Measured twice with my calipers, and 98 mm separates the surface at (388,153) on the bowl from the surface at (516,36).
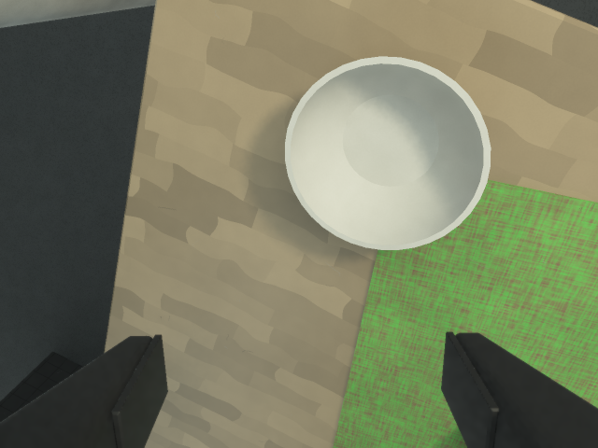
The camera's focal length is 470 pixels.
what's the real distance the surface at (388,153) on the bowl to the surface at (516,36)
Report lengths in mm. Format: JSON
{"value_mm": 98}

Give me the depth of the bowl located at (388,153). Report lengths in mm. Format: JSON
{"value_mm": 313}

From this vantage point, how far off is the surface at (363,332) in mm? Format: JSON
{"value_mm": 397}

